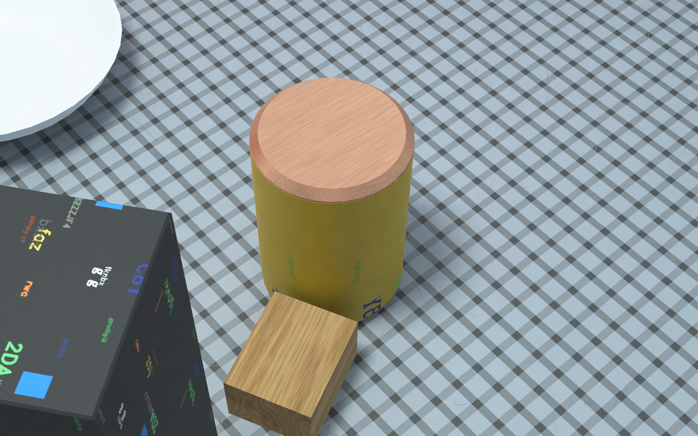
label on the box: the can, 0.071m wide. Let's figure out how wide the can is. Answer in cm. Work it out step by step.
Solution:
Real size ≈ 7.1 cm (from the question)
So the width is 7.1 cm.
